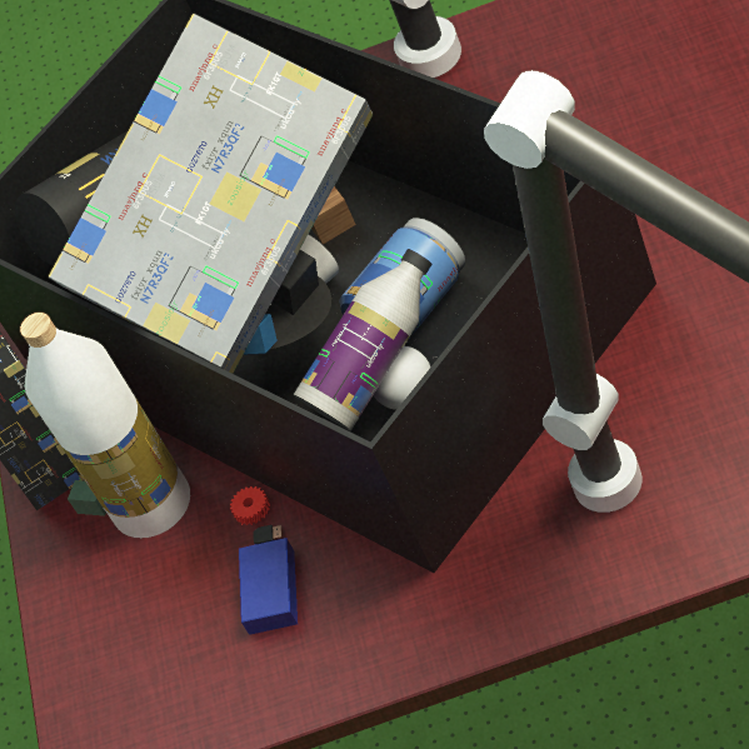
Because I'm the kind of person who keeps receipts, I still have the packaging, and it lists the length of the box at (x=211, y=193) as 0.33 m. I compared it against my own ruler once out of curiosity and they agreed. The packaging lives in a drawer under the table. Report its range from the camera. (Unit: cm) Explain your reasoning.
True span ≈ 33.0 cm (as stated)
Edges: (139, 326), (284, 59)
Span in the image = sqrt((284 - 139)^2 + (326 - 59)^2) = 304 px
Focal length ≈ 2330 px
Distance from the camera = focal length * true span / span in the image = 2330 * 33.0 / 304 = 252.9 cm
